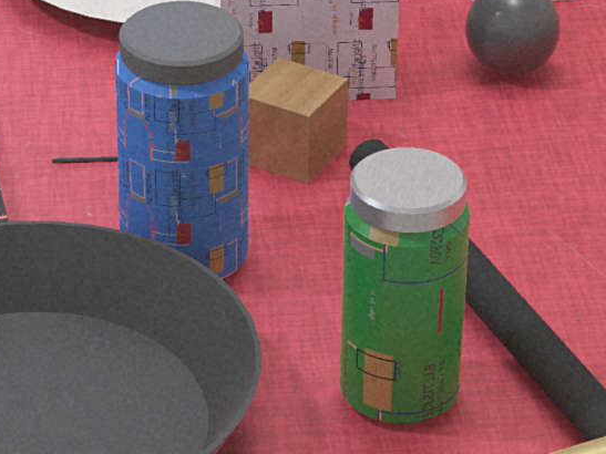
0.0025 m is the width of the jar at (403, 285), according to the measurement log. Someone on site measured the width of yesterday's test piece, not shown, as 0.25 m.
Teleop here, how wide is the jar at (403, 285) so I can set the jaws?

Roughly 0.06 m. The 0.0025 m figure must have the wrong number or unit.

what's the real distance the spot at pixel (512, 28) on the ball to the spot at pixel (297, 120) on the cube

Around 0.16 m

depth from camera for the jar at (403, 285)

Around 1.36 m

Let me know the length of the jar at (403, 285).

Around 0.14 m

